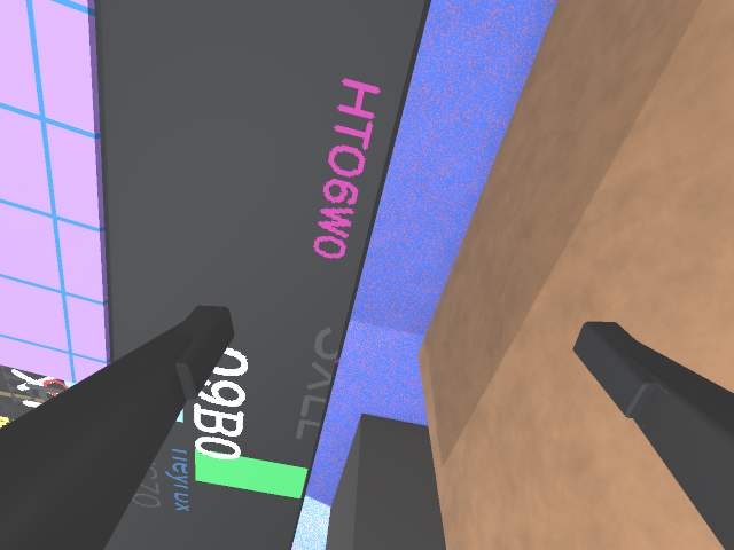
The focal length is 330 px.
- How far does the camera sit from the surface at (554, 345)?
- 43.4 centimetres
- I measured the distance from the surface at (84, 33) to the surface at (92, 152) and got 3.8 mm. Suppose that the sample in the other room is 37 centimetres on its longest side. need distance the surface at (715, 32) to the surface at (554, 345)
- 35.6 centimetres
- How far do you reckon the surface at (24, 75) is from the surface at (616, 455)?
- 47.5 centimetres
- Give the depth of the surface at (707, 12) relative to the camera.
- 32.4 centimetres
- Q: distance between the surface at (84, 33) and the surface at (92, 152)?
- Roughly 3.8 centimetres. The 3.8 mm figure must have the wrong number or unit.
